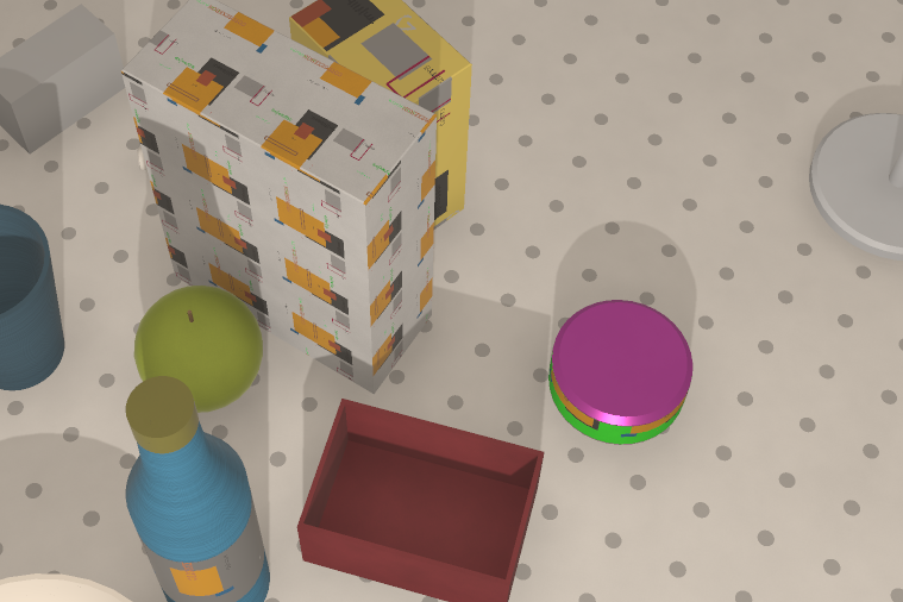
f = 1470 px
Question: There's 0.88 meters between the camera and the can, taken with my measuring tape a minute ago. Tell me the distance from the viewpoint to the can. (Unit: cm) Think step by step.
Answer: Distance from the camera ≈ 88.0 cm (your figure)
Answer: 88.0 cm
